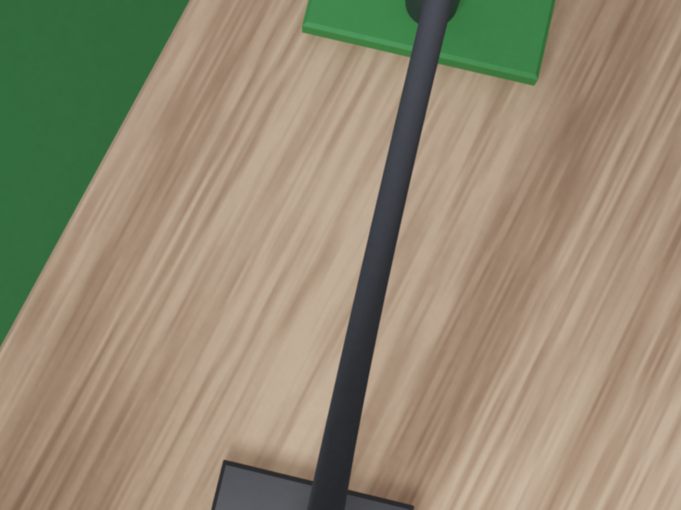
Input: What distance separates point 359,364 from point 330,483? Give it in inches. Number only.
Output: 2.5
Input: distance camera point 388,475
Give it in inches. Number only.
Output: 25.4
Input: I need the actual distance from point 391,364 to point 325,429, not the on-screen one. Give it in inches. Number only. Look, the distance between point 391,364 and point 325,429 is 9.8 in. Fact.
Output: 9.8
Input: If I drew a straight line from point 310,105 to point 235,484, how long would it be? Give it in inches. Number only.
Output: 7.6
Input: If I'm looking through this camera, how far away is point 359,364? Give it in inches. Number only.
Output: 17
